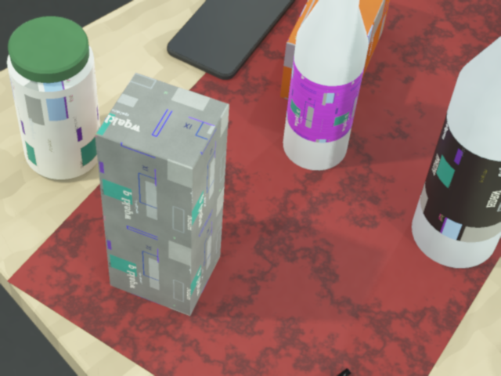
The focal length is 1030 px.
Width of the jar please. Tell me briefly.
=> For the jar, the width is 6.8 cm.
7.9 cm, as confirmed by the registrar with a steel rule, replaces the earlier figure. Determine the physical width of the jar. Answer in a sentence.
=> The physical width of the jar comes out to 7.9 cm.
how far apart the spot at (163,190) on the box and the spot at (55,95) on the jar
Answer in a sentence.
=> The 3D distance between the spot at (163,190) on the box and the spot at (55,95) on the jar comes to 19 cm.
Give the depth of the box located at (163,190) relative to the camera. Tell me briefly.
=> The box located at (163,190) sits 84.5 cm from the camera.
